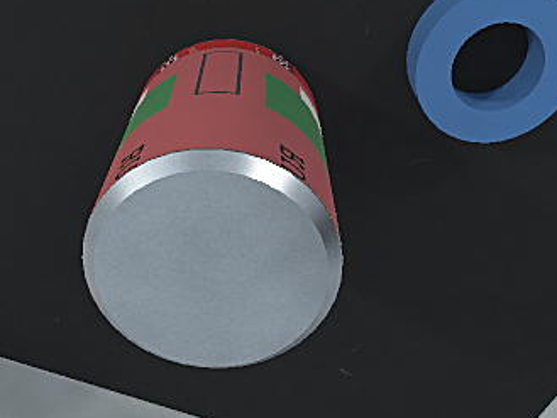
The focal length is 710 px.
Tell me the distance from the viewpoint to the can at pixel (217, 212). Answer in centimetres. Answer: 19
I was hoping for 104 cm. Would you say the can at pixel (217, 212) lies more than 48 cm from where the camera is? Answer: no
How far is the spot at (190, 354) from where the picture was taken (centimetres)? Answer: 21
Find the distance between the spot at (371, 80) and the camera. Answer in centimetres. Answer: 29
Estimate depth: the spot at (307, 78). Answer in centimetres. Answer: 29
